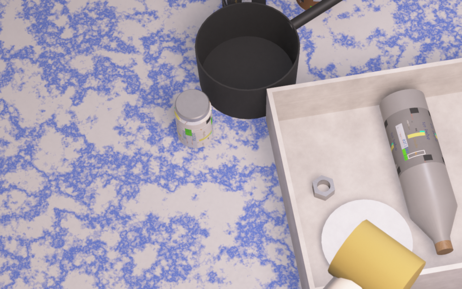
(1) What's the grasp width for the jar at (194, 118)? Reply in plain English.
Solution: The jar at (194, 118) measures 0.07 m across.
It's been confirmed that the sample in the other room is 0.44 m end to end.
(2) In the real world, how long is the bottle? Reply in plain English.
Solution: The true length of the bottle, not its pixel size, is 0.32 m.
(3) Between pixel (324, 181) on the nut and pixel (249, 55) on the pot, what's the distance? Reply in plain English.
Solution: The straight-line distance between pixel (324, 181) on the nut and pixel (249, 55) on the pot is 0.32 m.
